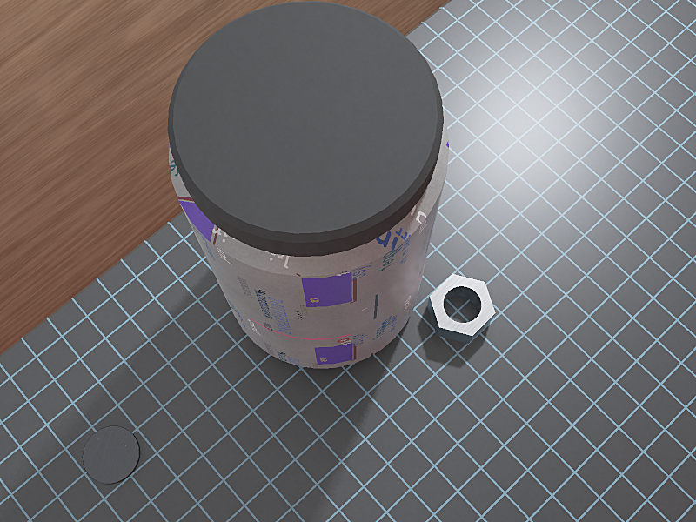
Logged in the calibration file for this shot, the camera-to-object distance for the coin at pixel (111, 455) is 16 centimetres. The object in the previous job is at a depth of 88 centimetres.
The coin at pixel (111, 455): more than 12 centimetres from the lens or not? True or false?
true
